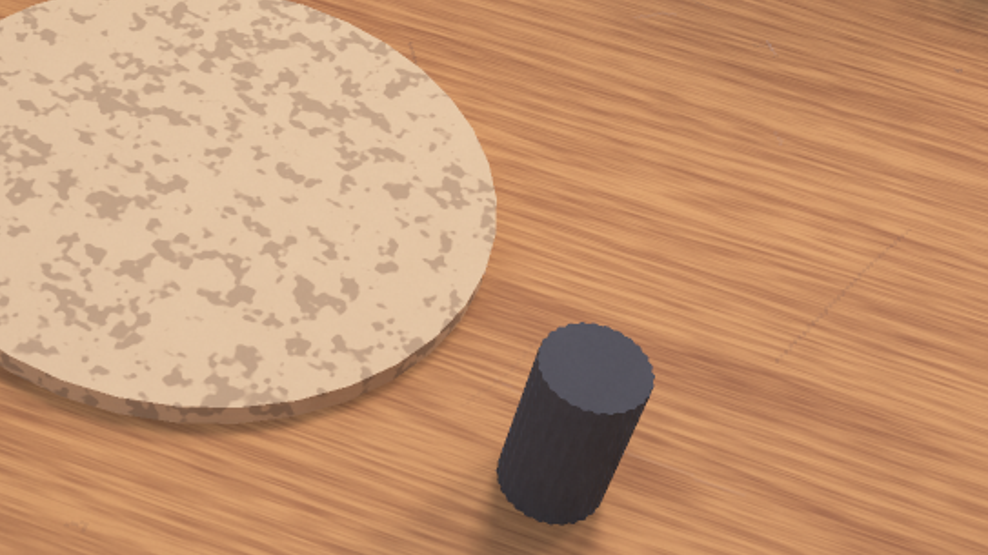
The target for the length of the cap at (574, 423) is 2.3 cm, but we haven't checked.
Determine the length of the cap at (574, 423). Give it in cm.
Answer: 3.1 cm
